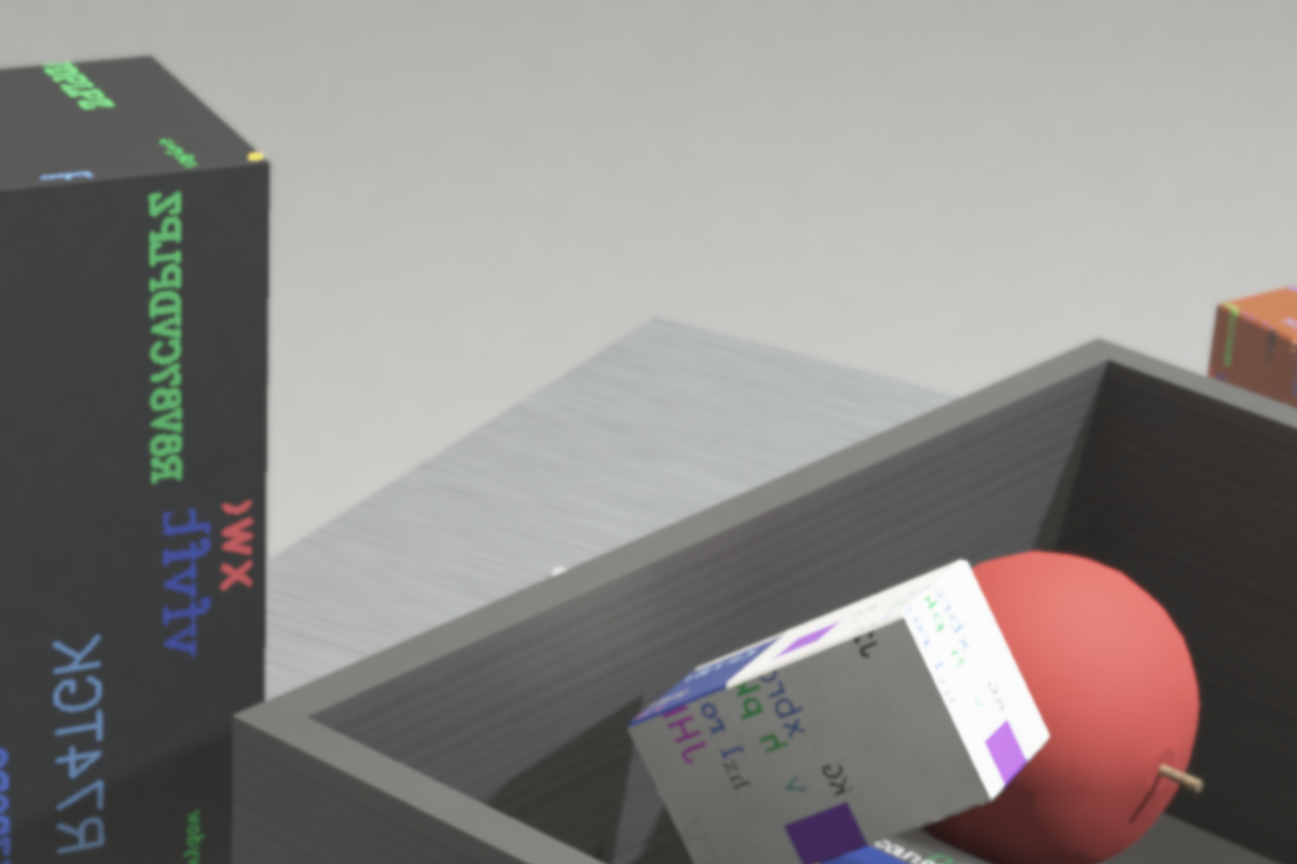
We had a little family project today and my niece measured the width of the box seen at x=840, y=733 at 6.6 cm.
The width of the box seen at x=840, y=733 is 6.6 cm.
